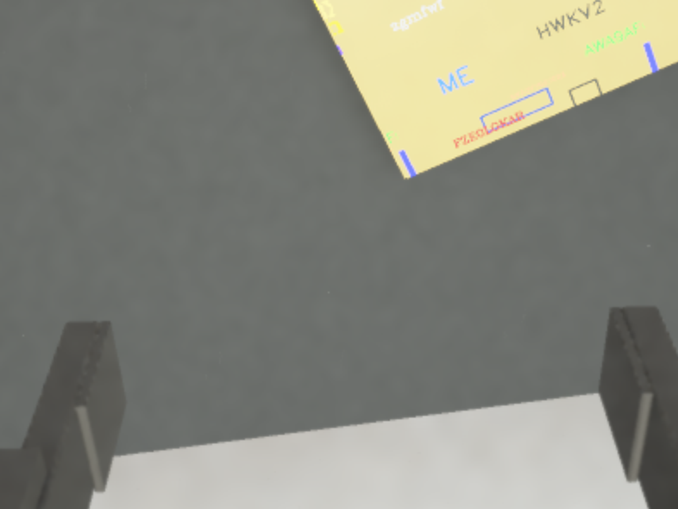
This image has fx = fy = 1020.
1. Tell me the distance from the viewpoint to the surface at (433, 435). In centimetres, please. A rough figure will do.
87 cm
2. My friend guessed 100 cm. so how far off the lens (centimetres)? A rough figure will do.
87 cm
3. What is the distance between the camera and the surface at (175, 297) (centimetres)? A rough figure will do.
53 cm
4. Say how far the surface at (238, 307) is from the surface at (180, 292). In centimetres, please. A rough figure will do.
3 cm
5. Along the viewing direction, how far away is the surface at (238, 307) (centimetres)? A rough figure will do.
53 cm
